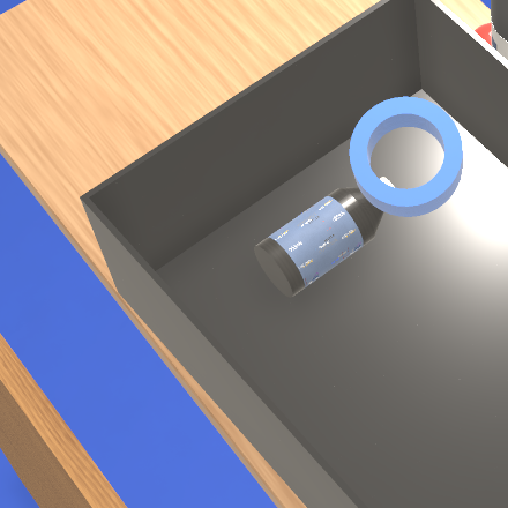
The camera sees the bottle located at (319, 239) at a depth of 159 centimeters.
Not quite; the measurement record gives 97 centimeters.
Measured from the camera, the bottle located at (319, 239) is 97 centimeters away.
